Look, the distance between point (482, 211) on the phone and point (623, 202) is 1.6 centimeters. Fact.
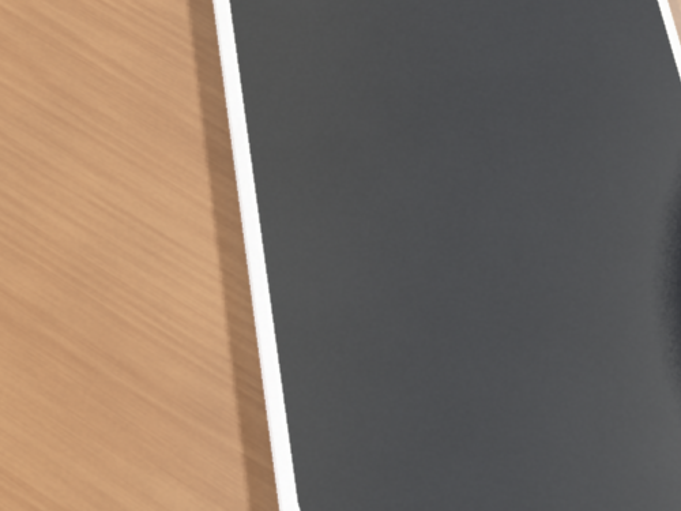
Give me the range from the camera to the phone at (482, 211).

About 29.7 centimeters

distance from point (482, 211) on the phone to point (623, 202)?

1.6 centimeters

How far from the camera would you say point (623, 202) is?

About 29.9 centimeters

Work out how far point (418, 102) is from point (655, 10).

About 3.3 centimeters

